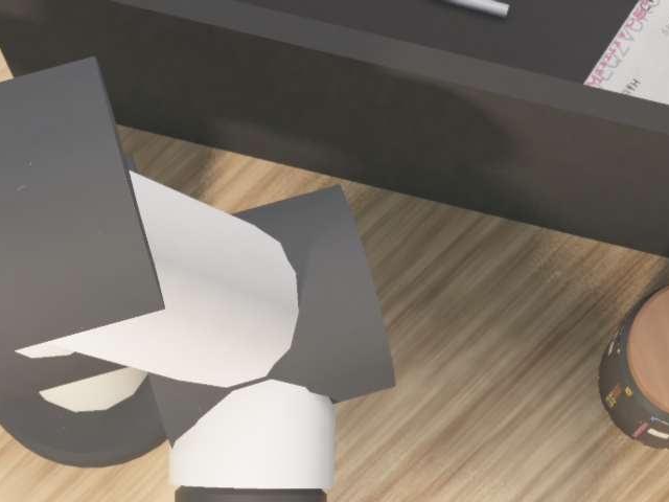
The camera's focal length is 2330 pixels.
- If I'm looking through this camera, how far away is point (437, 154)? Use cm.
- Around 110cm.
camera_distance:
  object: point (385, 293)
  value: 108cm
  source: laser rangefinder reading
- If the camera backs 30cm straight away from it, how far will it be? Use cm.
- 138cm.
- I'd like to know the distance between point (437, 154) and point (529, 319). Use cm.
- Around 11cm.
